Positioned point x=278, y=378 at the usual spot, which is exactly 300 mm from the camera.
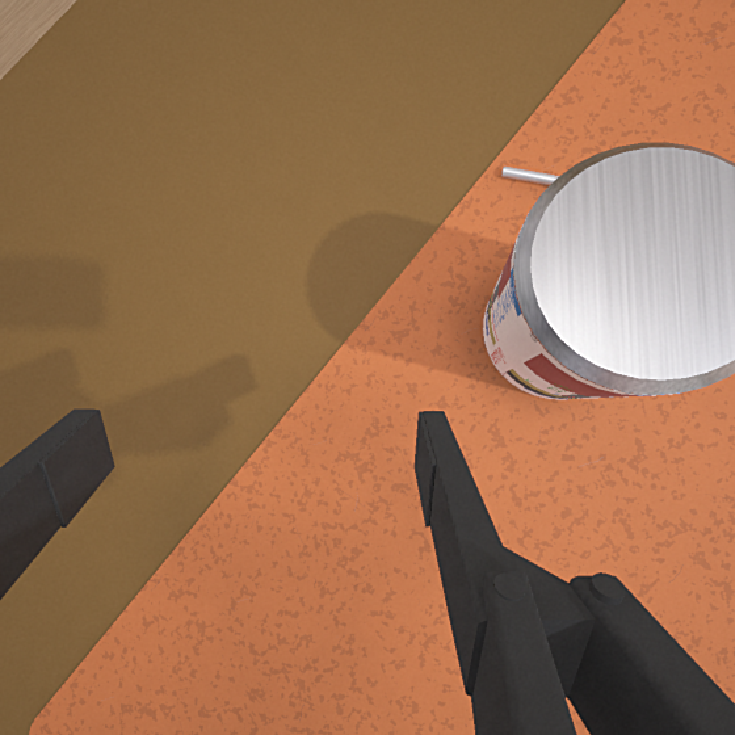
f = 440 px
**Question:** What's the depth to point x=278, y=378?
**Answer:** 300 mm

